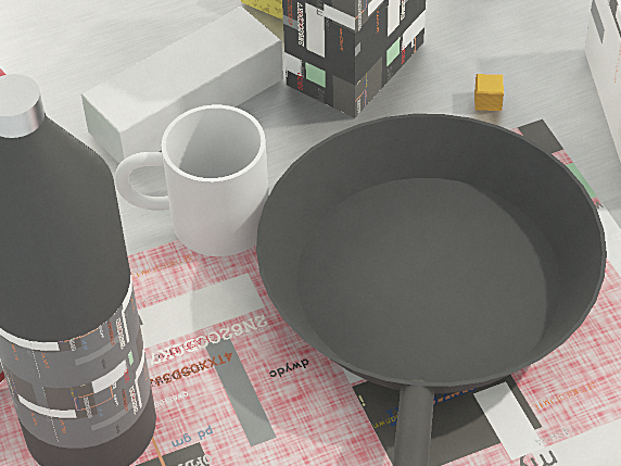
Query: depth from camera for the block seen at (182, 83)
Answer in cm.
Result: approximately 117.2 centimetres
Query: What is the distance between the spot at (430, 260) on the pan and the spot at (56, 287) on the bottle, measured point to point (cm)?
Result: approximately 34.4 centimetres
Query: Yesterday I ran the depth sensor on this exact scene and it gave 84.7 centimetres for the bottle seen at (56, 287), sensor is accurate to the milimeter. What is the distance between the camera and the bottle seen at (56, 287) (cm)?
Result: 84.7 centimetres
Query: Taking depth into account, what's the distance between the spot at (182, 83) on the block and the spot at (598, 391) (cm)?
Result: approximately 38.6 centimetres
